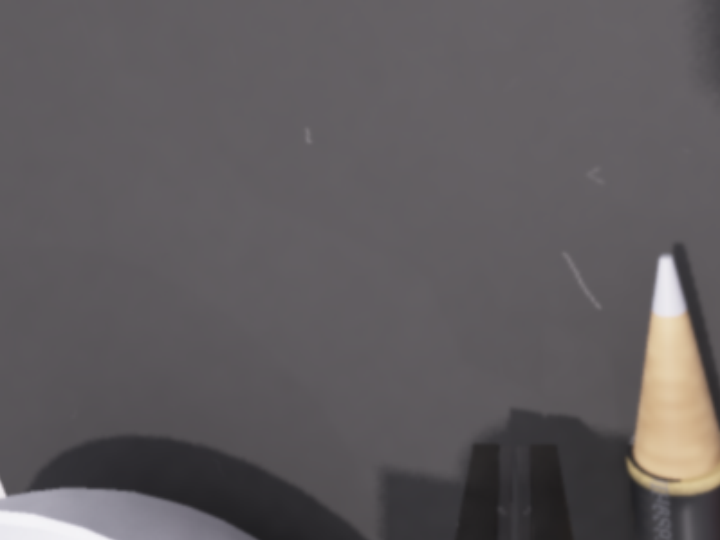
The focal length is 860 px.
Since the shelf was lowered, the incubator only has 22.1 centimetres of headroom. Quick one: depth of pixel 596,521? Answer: About 16.2 centimetres
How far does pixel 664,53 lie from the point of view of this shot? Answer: About 12 centimetres
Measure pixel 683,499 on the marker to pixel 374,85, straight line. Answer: About 8.4 centimetres
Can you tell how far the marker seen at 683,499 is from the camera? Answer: About 13.1 centimetres
